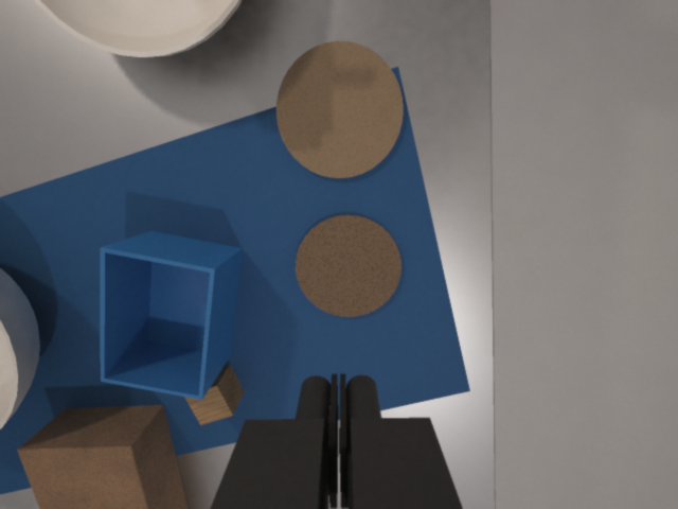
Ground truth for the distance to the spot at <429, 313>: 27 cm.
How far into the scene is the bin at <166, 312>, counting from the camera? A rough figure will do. 27 cm
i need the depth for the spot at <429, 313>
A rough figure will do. 27 cm
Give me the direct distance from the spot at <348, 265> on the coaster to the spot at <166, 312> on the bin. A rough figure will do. 16 cm
